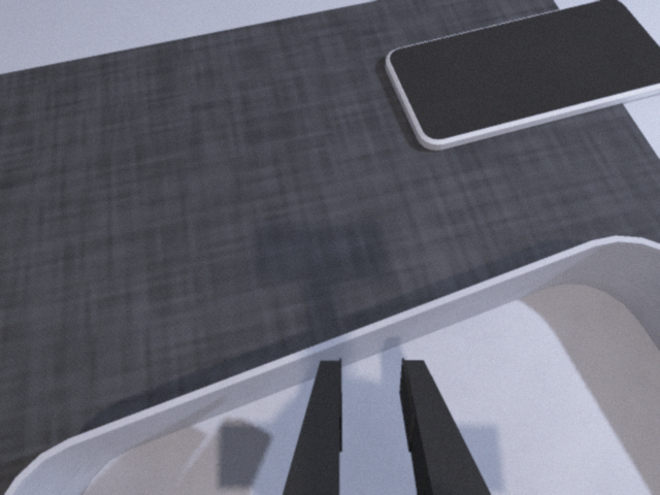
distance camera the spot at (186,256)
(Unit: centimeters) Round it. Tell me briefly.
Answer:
I'd say 23 cm.
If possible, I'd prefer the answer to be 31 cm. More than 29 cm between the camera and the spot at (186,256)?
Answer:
nope
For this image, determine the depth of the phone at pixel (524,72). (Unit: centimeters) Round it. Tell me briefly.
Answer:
That's 26 cm.
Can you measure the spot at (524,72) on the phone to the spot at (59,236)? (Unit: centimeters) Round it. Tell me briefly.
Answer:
Roughly 28 cm in a straight line.
